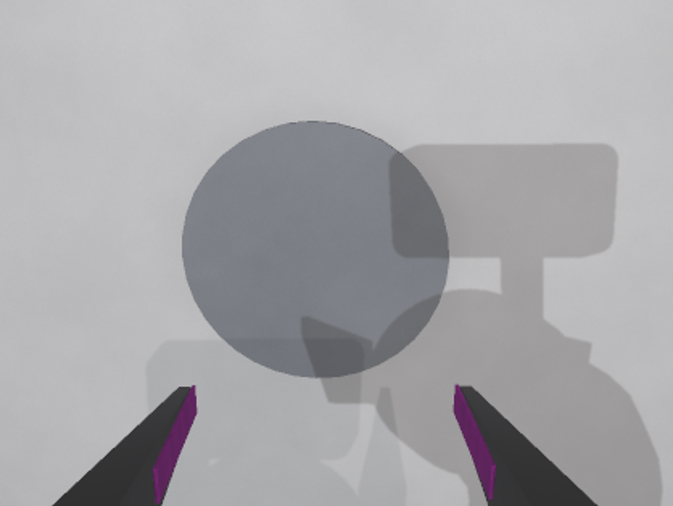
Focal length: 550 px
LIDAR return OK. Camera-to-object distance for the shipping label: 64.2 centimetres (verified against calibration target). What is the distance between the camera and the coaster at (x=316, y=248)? Roughly 21.4 centimetres
